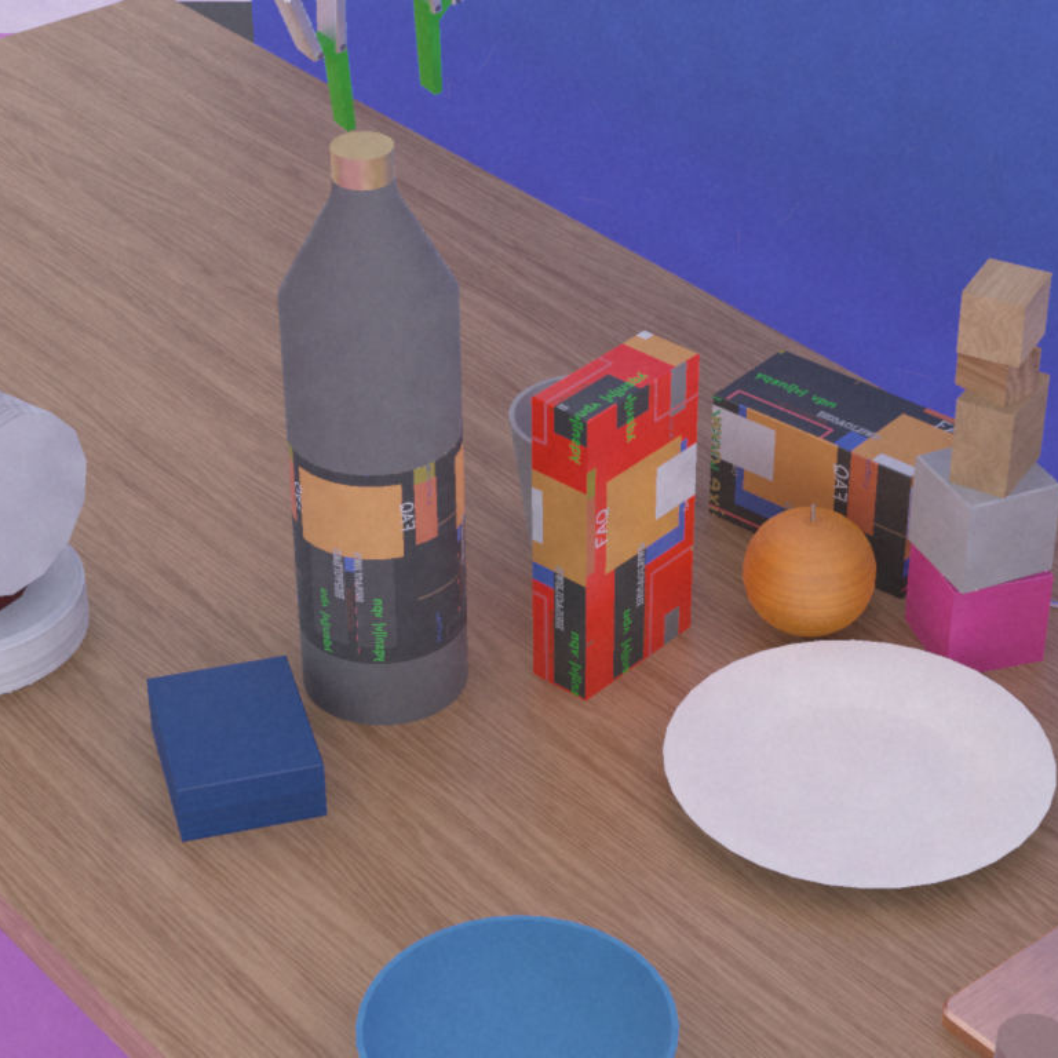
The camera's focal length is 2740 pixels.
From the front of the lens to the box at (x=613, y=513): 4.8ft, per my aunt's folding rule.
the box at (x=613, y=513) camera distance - 4.8ft
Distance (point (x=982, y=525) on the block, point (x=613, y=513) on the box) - 0.7ft
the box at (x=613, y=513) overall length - 0.6ft
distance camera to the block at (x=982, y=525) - 4.8ft
